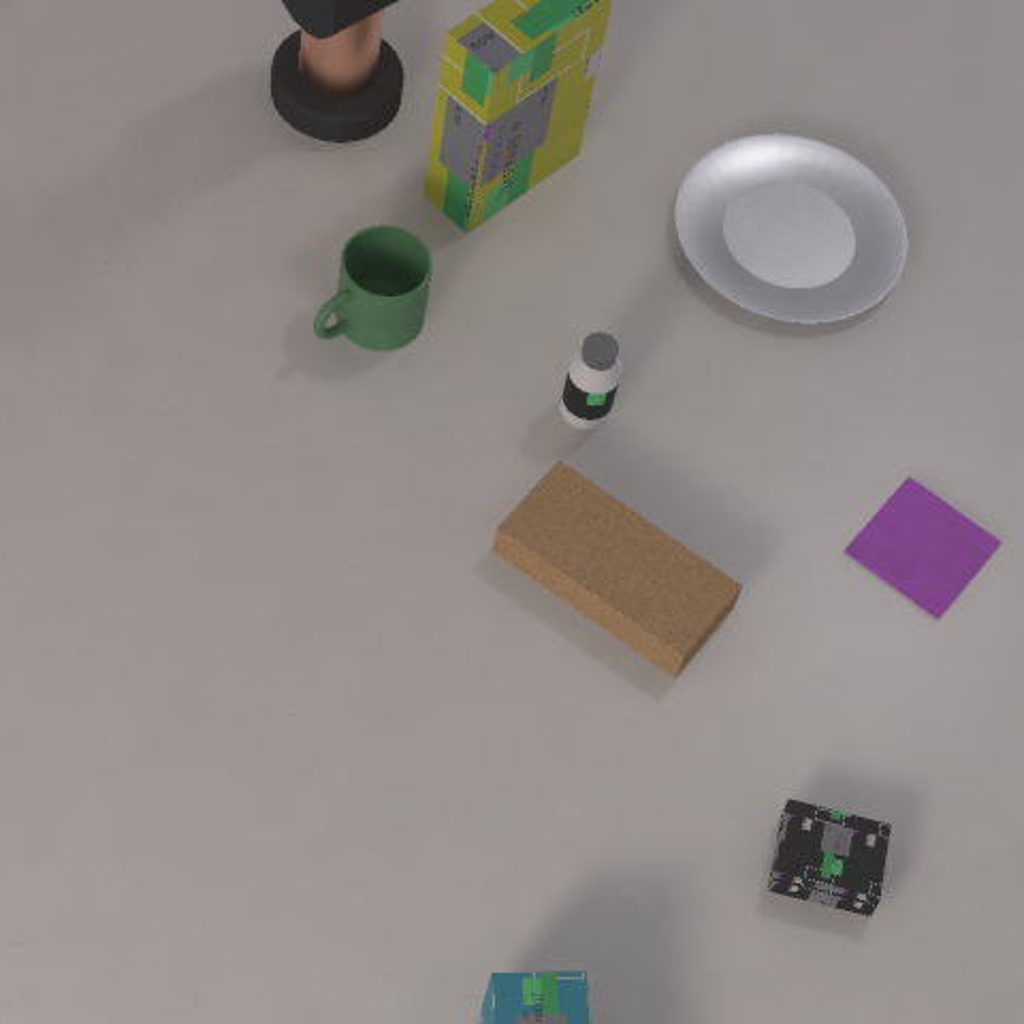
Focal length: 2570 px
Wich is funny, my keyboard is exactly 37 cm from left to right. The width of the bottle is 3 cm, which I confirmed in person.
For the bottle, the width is 3 cm.
